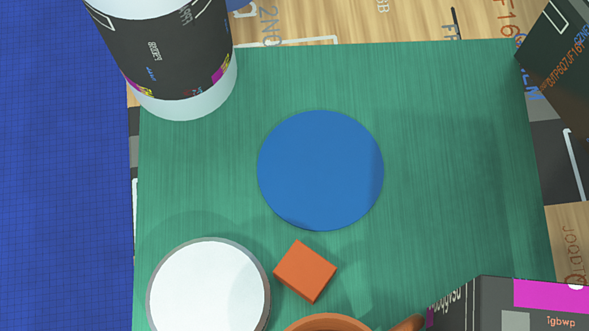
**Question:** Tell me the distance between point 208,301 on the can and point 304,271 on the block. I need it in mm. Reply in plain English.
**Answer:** The segment joining point 208,301 on the can and point 304,271 on the block has a length of 69 mm.

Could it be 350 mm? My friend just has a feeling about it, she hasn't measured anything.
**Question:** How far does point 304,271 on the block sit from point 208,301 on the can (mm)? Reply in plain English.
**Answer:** From point 208,301 on the can to point 304,271 on the block it is 69 mm.

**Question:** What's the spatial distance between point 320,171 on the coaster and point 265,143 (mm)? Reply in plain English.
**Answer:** Measured point to point, point 320,171 on the coaster and point 265,143 are 48 mm apart.

